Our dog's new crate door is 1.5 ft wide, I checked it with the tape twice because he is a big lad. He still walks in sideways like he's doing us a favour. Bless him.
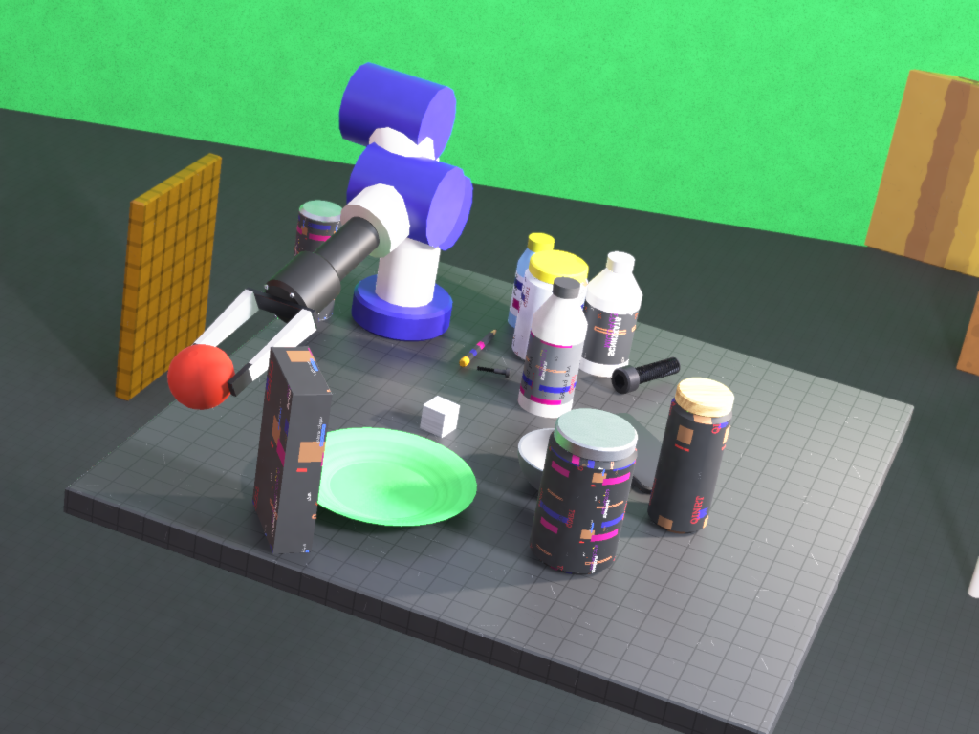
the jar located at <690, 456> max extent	0.5 ft
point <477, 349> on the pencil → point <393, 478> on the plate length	1 ft
